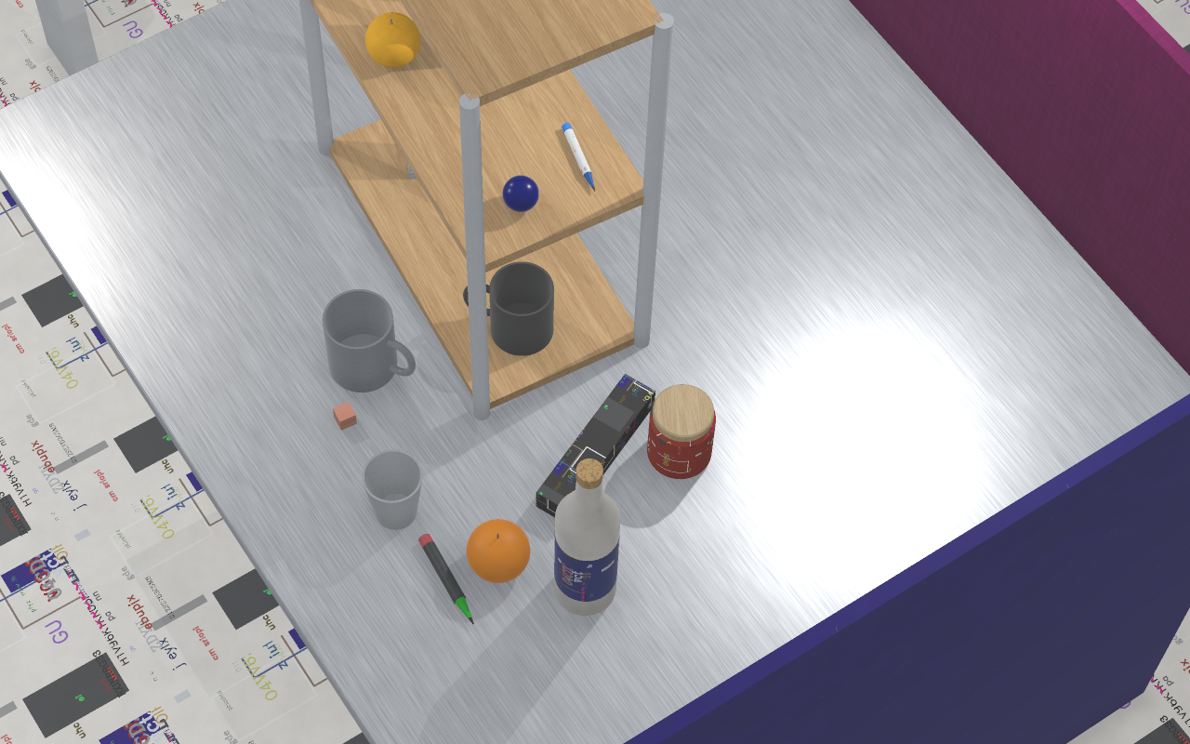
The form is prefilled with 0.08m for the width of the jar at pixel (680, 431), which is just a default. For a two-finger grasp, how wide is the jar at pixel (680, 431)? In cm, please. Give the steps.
Depth: about 296.3 cm
Endpoints: (649, 429), (713, 434)
Size in pixels = sqrt((713 - 649)^2 + (434 - 429)^2) = 64 px
Focal length: about 2420 px
True size = depth * size in pixels / focal length = 296.3 * 64 / 2420 = 7.8 cm
